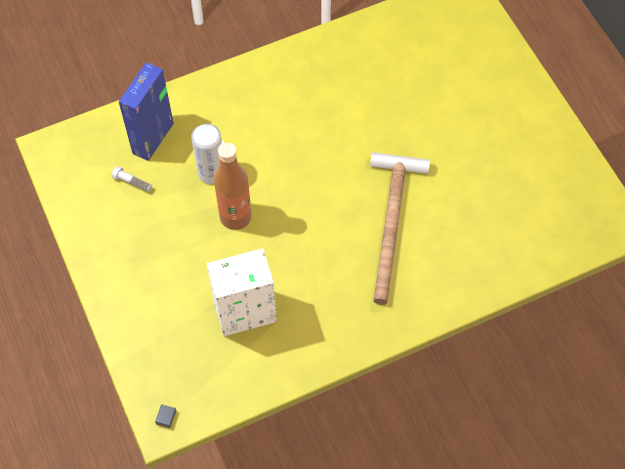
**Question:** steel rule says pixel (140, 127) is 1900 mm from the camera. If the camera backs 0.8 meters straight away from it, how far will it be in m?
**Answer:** Going by the figure you gave, it's 2.7 meters.

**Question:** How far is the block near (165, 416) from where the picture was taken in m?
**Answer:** The camera is 1.77 meters from the block near (165, 416).

